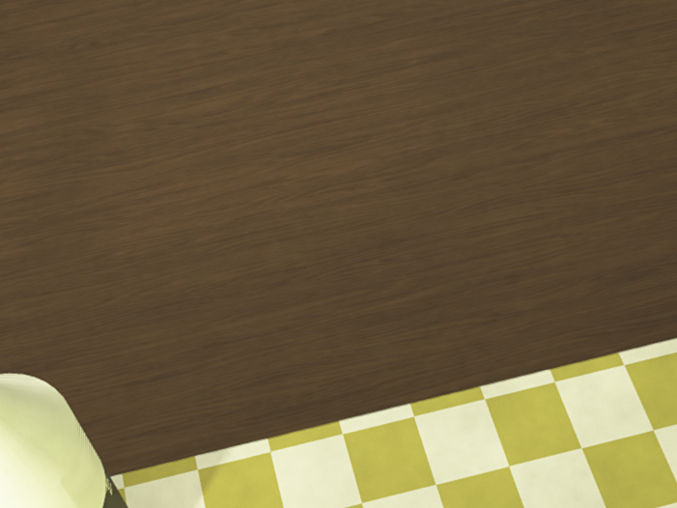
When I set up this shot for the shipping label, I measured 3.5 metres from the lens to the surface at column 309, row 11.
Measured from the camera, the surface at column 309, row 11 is 3.5 metres away.
